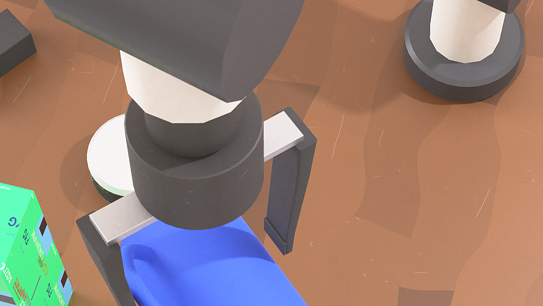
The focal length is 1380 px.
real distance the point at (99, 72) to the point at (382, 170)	11.2 inches.
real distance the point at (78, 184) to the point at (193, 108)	24.4 inches.
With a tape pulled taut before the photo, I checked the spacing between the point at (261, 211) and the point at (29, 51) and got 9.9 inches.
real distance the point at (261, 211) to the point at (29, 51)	9.9 inches.
